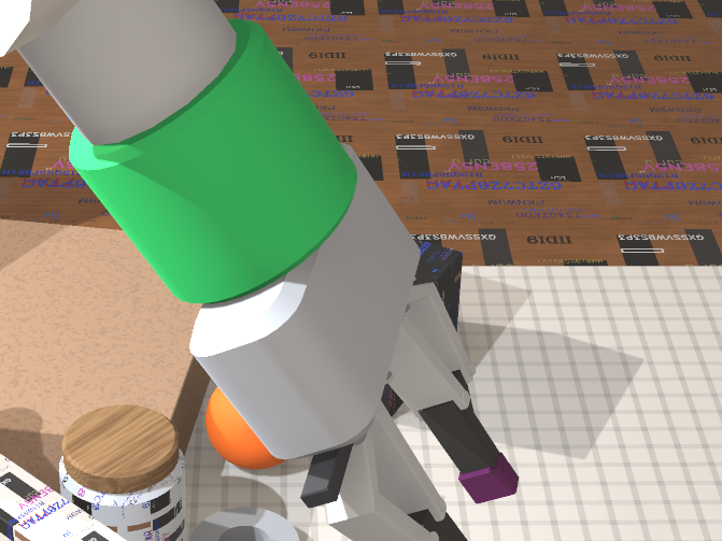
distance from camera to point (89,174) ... 19.5 in.
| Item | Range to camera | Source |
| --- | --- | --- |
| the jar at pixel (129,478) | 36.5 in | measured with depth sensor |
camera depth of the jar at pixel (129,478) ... 36.5 in.
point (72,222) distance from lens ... 100.8 in.
